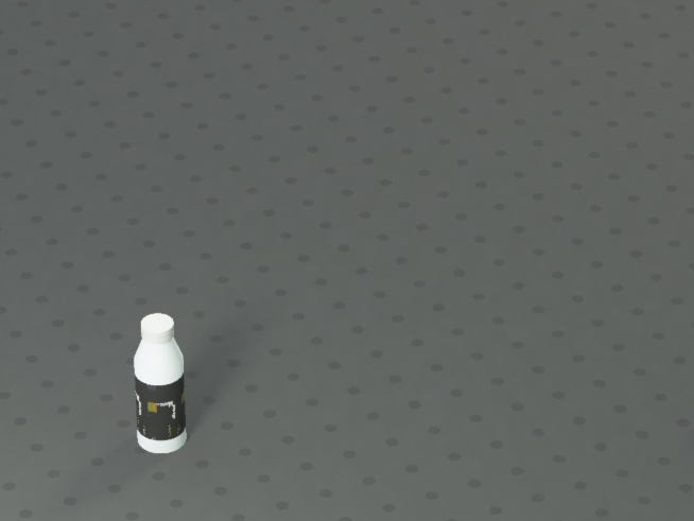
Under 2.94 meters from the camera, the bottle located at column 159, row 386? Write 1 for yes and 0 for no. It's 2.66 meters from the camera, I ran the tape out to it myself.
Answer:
1
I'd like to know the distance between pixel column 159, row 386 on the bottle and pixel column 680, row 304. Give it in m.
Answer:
Roughly 0.42 meters
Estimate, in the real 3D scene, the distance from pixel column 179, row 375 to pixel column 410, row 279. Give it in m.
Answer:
Roughly 0.26 meters
